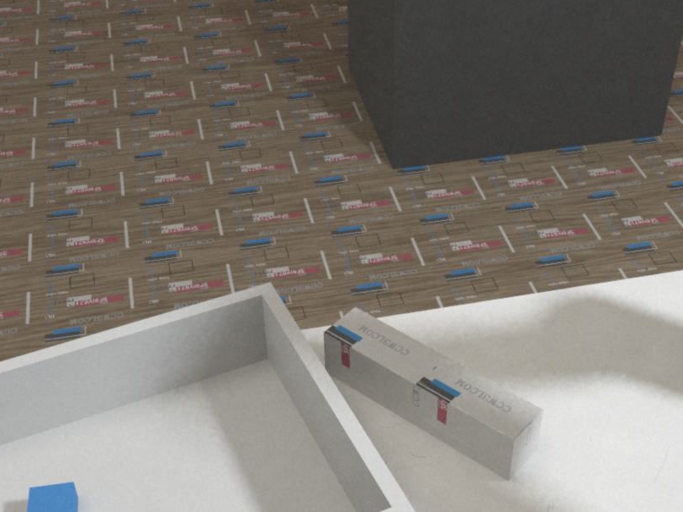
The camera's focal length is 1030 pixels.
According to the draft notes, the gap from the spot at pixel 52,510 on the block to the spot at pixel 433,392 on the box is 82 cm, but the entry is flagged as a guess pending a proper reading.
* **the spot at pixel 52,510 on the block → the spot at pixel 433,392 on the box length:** 28.9 cm
